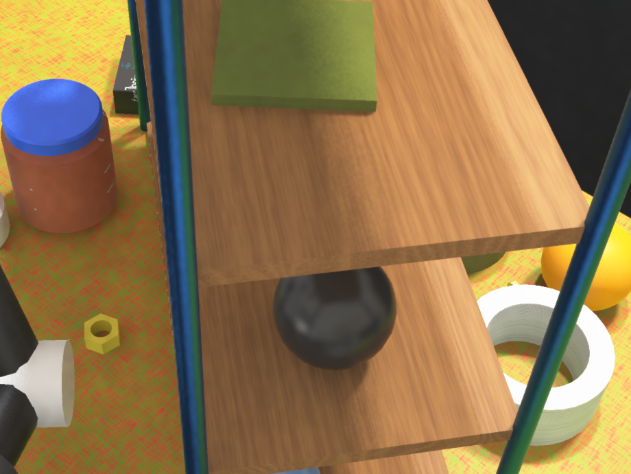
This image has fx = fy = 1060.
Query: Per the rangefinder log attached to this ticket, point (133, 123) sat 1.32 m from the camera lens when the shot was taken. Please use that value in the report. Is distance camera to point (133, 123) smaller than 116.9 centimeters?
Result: no
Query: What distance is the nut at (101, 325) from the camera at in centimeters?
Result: 109.9 centimeters
